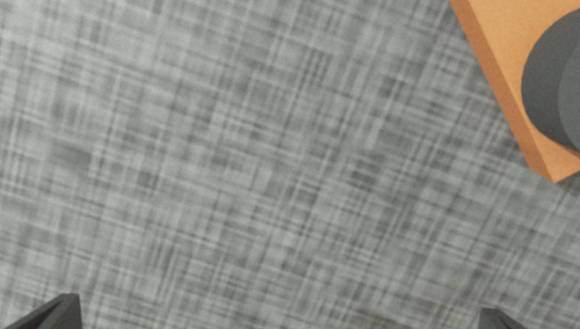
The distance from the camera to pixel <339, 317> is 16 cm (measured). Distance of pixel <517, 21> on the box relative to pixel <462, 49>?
In the real scene, pixel <517, 21> on the box and pixel <462, 49> are separated by 1.8 cm, point to point.
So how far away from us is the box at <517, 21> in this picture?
Along the camera's viewing axis, the box at <517, 21> is 12 cm out.
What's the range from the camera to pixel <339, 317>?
Pixel <339, 317> has a depth from the camera of 16 cm.
